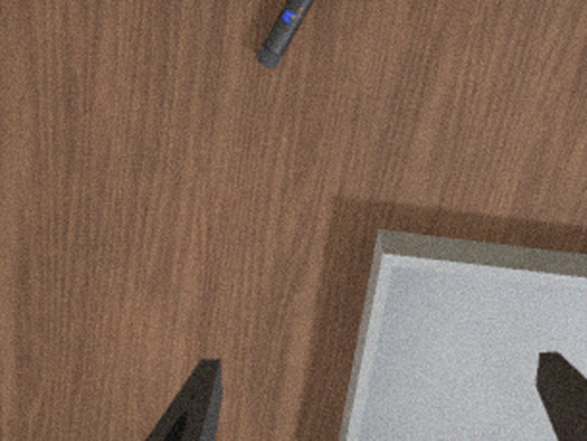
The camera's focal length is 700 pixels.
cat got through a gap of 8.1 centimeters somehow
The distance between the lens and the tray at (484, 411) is 51.7 centimeters.
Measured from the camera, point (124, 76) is 41.9 centimeters away.
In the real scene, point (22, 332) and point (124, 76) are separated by 20.4 centimeters, point to point.
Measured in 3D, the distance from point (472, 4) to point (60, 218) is 29.1 centimeters.
